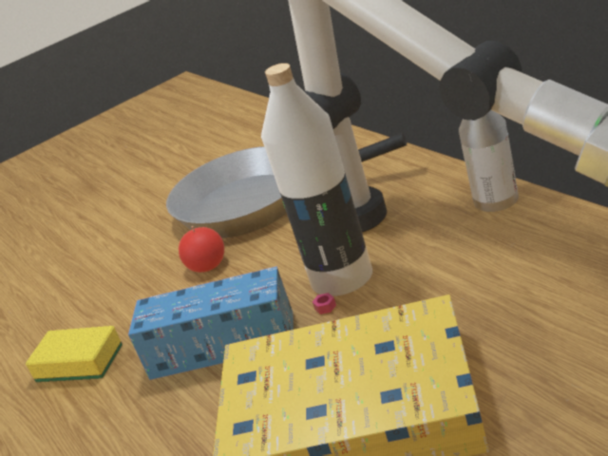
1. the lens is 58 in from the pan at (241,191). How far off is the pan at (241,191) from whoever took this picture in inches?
The camera is 58 in from the pan at (241,191).
